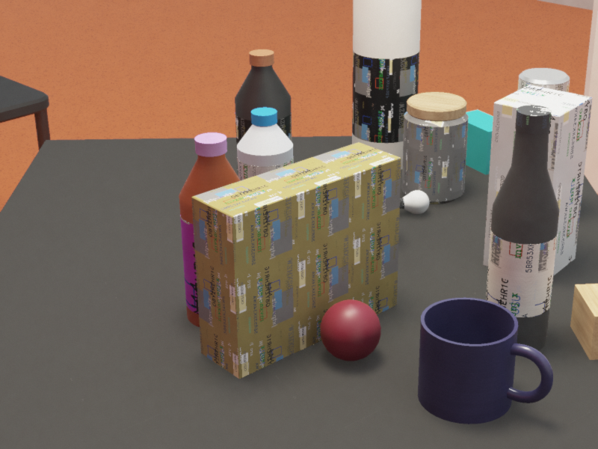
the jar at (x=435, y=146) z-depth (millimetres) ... 1272
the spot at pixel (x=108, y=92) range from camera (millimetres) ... 3795
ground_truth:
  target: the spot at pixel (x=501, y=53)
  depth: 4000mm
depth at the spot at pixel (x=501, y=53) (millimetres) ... 4000
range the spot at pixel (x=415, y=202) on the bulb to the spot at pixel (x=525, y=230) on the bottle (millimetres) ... 322
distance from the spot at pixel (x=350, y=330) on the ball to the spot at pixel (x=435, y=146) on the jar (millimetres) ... 375
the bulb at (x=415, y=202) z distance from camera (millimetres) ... 1209
